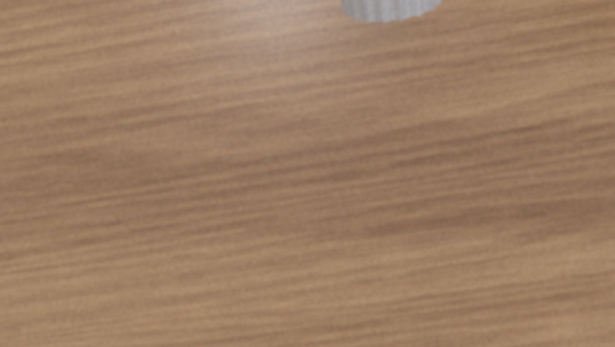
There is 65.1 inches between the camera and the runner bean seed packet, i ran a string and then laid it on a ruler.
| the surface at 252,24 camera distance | 16.8 inches. |
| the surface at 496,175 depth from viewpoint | 18.5 inches. |
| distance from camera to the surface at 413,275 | 20 inches. |
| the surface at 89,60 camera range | 17.3 inches. |
